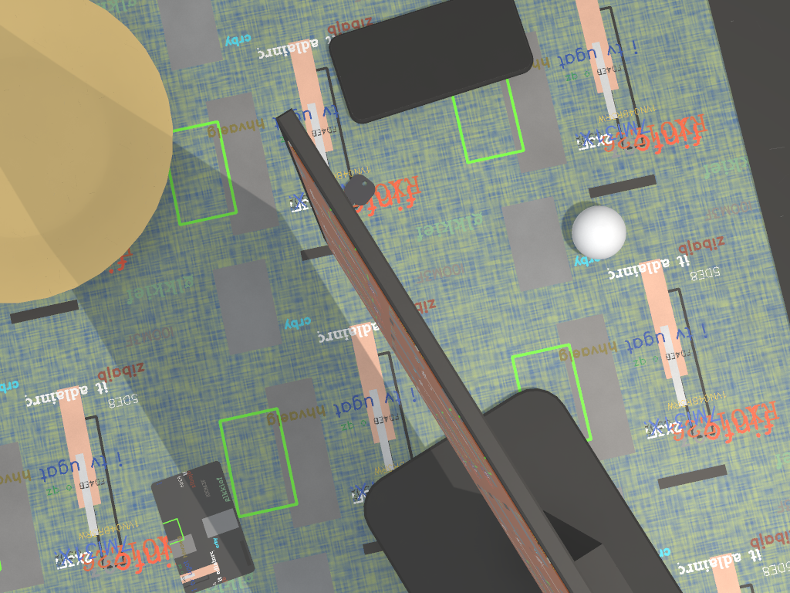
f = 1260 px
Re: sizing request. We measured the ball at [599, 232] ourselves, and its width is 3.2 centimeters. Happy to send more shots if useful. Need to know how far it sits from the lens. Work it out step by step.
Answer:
Actual span = 3.2 cm (as stated)
Edge pixels: (579, 251), (617, 213)
Span in the image = √((617 − 579)² + (251 − 213)²) = 54 px
Depth = focal length × actual span ÷ span in the image = 1260 × 3.2 ÷ 54 = 74.7 cm
